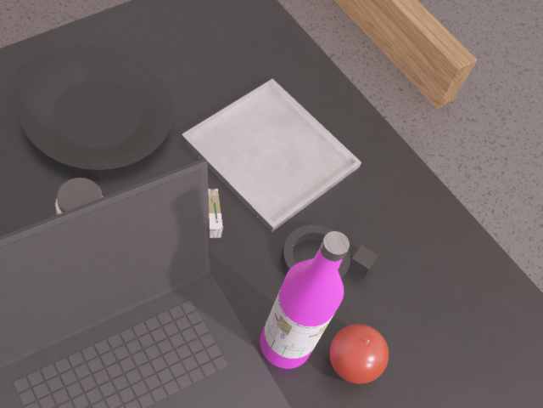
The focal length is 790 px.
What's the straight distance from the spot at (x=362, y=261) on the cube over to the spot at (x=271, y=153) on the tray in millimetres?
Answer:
248 mm or so.
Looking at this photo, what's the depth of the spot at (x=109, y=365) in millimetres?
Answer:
1064 mm or so.
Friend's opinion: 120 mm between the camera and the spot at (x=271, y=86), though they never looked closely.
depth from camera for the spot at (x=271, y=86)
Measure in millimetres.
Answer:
Around 1385 mm.
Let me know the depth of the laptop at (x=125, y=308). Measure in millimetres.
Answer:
1103 mm or so.
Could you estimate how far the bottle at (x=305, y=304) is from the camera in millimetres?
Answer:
It's about 957 mm away.
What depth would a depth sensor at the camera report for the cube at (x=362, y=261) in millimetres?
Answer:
Roughly 1199 mm.
